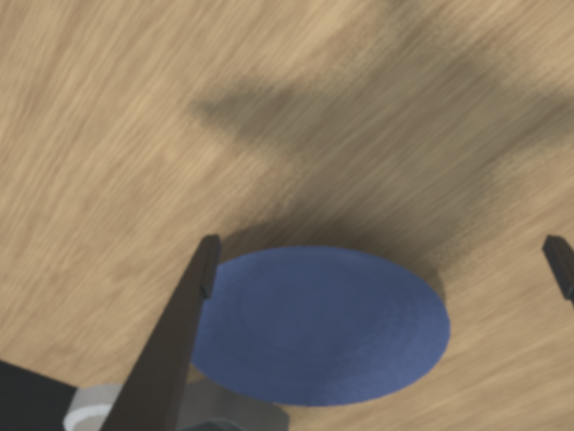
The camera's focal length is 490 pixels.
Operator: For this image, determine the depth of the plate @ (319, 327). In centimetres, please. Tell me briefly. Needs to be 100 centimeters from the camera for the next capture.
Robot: Looks like 33.3 centimeters.
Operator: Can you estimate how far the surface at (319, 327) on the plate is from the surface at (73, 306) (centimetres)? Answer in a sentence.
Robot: The distance is about 16.2 centimeters.
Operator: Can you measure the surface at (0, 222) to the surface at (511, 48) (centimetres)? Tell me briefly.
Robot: ~28.1 centimeters
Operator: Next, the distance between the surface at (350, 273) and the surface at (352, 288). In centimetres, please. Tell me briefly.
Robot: About 1.5 centimeters apart.
